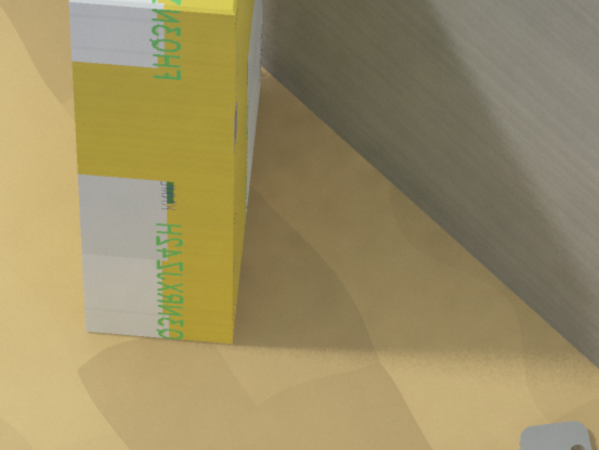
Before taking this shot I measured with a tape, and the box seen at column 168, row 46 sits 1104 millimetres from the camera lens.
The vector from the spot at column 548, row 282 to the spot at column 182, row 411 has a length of 119 millimetres.
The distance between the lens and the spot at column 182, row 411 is 1229 millimetres.
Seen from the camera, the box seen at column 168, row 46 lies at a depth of 1104 millimetres.
